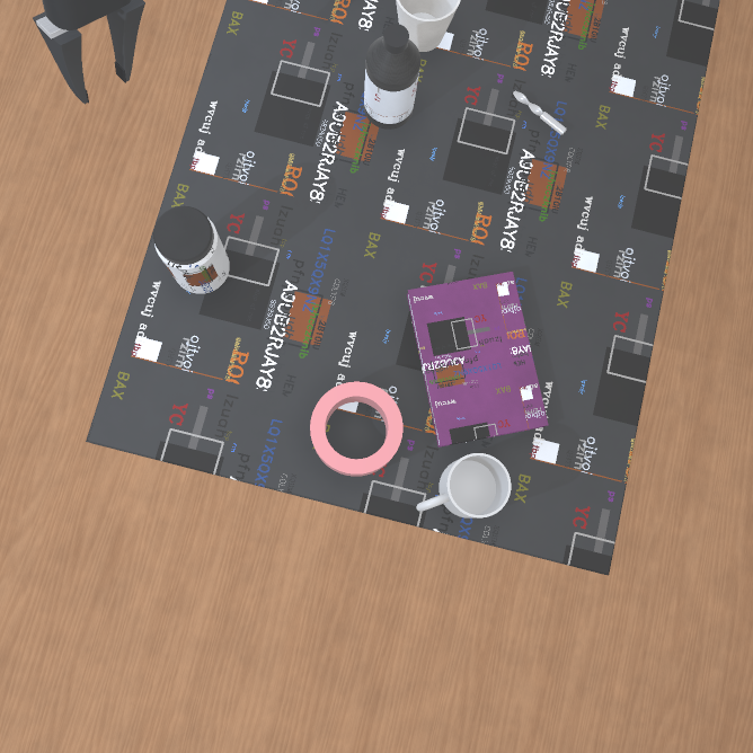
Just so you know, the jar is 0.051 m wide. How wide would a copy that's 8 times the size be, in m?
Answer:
That would be 0.408 m.
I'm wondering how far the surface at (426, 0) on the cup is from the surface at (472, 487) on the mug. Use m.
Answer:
I get 0.501 m.
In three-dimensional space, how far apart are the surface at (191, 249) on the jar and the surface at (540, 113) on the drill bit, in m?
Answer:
Straight line: 0.391 m.
